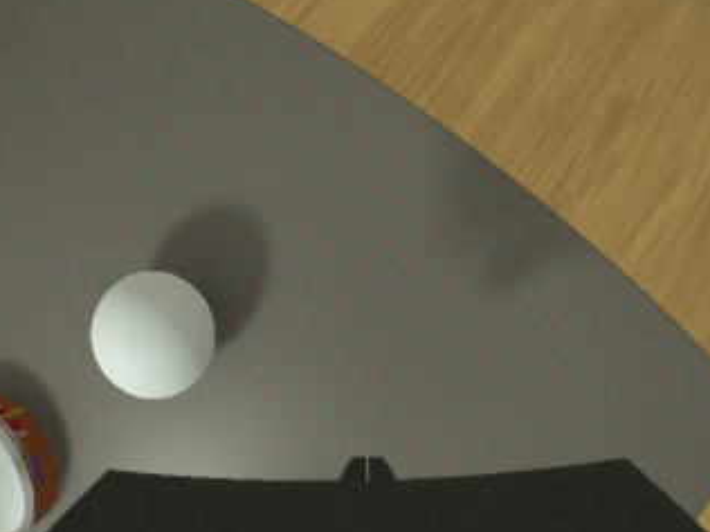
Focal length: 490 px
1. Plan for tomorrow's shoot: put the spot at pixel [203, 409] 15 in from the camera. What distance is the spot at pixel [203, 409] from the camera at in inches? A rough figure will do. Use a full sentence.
Along the camera's viewing axis, the spot at pixel [203, 409] is 9 in out.
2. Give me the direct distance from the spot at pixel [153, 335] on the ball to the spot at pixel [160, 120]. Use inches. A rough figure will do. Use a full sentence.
The straight-line distance between the spot at pixel [153, 335] on the ball and the spot at pixel [160, 120] is 5 in.
